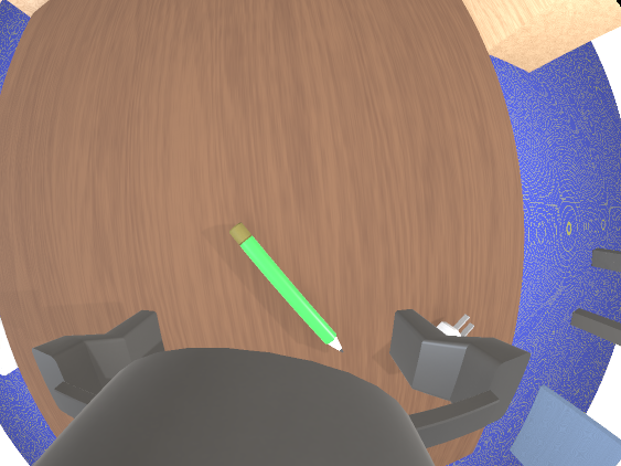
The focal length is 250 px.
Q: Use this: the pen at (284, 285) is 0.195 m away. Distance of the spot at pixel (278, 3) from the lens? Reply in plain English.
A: 0.192 m from the camera.
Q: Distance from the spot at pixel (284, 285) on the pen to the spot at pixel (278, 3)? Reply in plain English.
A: 0.294 m
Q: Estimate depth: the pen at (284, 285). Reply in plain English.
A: That's 0.195 m.
